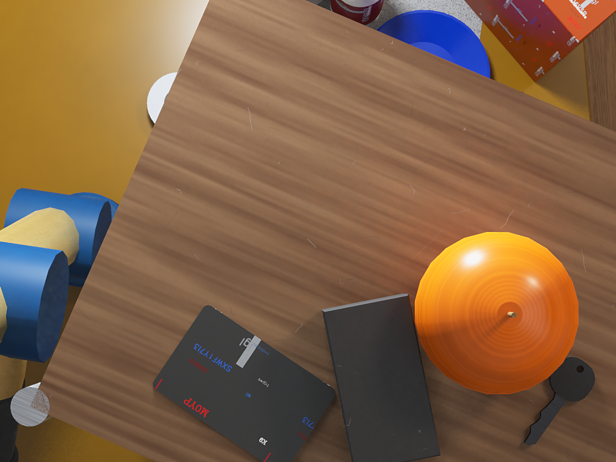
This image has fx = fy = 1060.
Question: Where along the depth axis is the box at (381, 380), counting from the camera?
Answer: Somewhere near 0.538m.

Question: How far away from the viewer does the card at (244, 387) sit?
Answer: Around 0.572m.

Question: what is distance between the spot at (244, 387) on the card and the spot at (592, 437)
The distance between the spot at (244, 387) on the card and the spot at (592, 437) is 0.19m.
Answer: I get 0.19m.

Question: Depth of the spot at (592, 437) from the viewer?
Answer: The depth is 0.571m.

